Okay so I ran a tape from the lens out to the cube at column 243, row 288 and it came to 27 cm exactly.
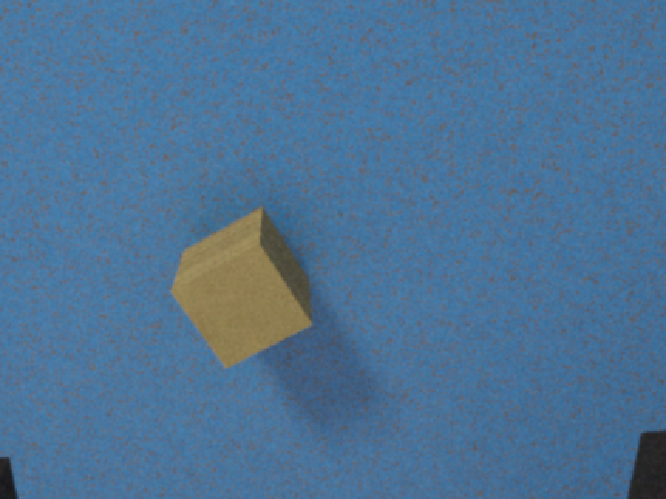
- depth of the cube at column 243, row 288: 27 cm
